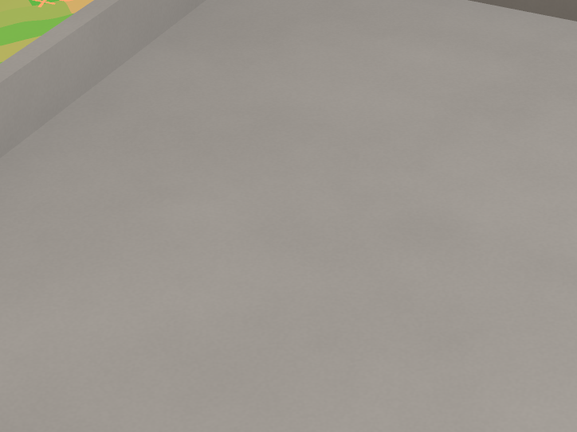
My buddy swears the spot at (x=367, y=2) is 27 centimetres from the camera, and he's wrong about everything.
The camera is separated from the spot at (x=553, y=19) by 35.3 centimetres.
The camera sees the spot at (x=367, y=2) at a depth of 36.3 centimetres.
